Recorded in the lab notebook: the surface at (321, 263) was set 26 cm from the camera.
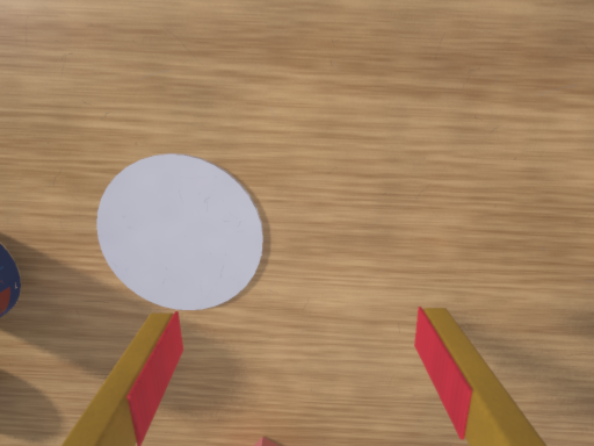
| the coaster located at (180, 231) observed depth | 25 cm |
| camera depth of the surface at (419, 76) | 22 cm |
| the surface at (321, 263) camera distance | 26 cm |
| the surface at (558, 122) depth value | 23 cm |
